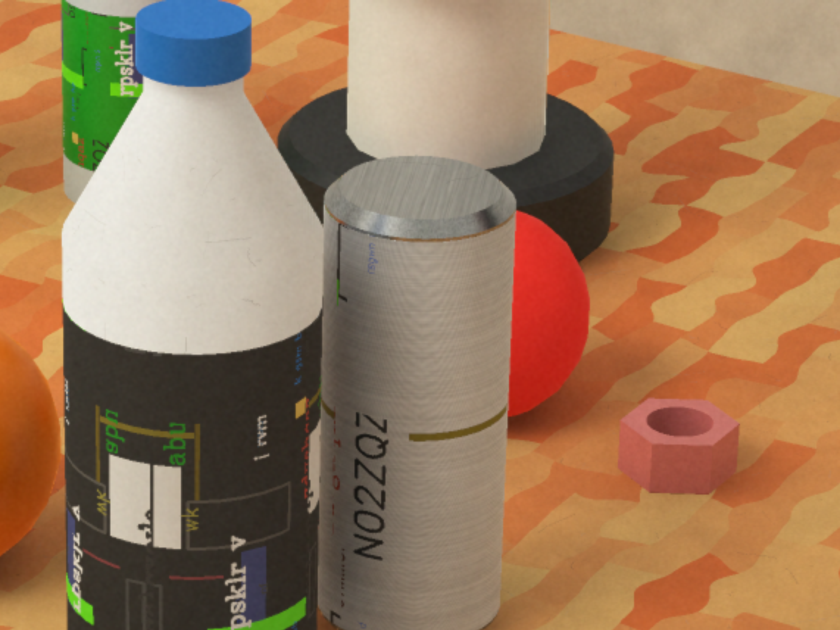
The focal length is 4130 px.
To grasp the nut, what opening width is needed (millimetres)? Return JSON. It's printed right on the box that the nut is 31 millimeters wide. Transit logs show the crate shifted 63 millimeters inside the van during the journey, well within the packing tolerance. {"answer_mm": 31}
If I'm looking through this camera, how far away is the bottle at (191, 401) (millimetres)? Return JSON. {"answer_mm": 921}
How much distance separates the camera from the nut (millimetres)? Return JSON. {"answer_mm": 1079}
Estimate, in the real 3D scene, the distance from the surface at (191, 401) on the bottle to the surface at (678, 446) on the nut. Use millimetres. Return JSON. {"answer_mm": 196}
